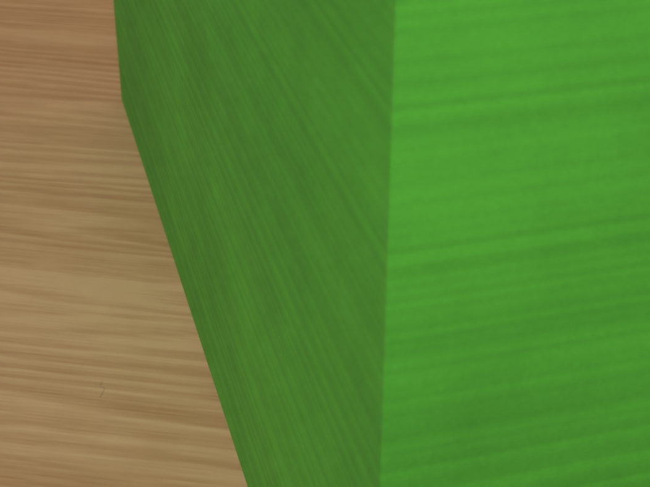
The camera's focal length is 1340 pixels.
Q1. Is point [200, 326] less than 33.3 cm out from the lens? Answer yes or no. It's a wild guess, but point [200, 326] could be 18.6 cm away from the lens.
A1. no

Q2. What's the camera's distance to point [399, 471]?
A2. 23.8 cm

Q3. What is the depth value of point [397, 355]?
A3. 22.4 cm

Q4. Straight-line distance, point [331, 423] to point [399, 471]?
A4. 3.6 cm

